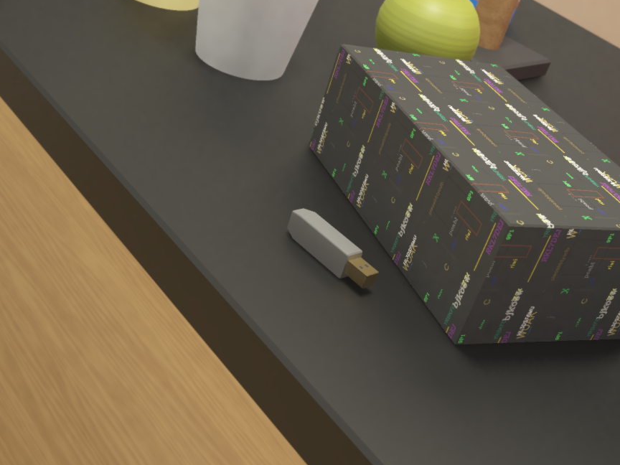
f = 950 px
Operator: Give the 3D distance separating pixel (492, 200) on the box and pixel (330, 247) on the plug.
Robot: Taking depth into account, pixel (492, 200) on the box and pixel (330, 247) on the plug are 0.076 m apart.
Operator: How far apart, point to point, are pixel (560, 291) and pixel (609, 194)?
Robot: The 3D distance between pixel (560, 291) and pixel (609, 194) comes to 0.054 m.
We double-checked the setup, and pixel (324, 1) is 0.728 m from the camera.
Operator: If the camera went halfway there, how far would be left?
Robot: Going by the figure you gave, it's 0.364 m.
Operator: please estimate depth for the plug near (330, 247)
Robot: The distance from the camera to the plug near (330, 247) is 0.4 m.
